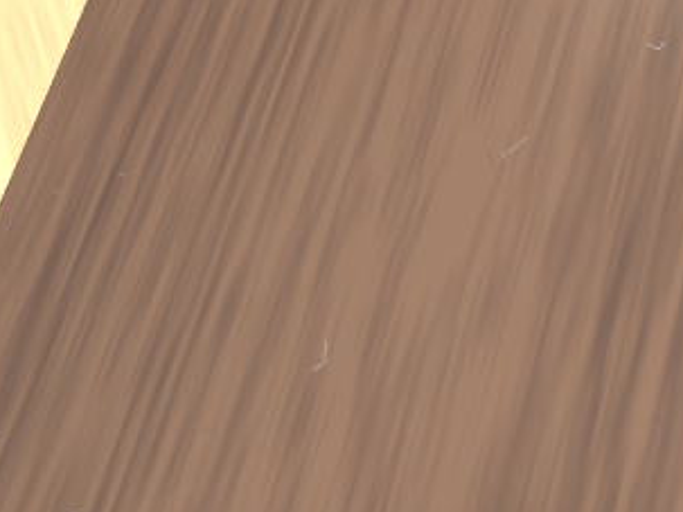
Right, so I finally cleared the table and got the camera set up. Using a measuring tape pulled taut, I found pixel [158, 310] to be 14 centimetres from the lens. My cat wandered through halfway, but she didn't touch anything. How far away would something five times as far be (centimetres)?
70 centimetres
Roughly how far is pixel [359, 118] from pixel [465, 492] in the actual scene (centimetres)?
7 centimetres
